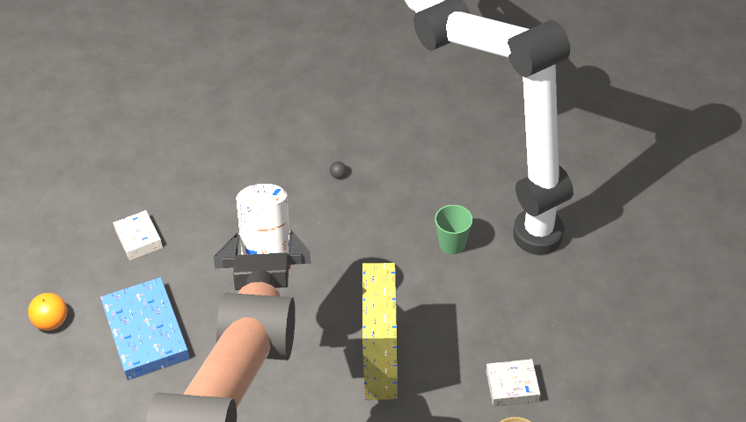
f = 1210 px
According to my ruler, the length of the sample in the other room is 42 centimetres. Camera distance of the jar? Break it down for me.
Physical span ≈ 11.9 cm
Endpoints: (262, 184), (263, 253)
Span in the image = sqrt((263 - 262)^2 + (253 - 184)^2) = 69 px
Depth = focal length * physical span / span in the image = 1210 * 11.9 / 69 = 208.7 cm
